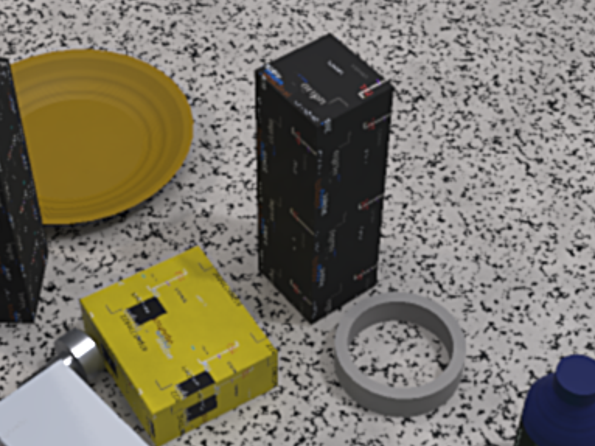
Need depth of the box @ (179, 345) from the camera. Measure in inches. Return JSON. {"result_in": 35.1}
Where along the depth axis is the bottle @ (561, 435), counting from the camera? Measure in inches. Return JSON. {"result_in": 31.2}
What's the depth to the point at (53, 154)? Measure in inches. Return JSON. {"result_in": 42}
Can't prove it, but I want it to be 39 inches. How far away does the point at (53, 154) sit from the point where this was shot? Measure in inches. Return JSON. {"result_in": 42}
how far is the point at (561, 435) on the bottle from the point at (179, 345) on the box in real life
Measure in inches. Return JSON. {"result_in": 10.5}
